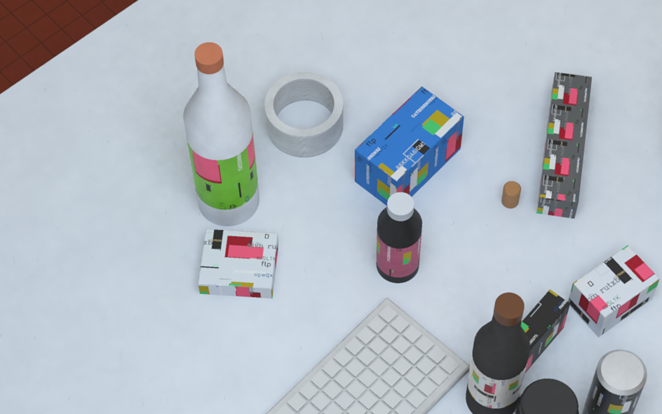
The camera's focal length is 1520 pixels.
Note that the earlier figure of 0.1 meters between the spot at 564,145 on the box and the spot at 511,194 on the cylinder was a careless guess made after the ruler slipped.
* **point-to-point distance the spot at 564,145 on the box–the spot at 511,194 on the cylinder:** 0.09 meters
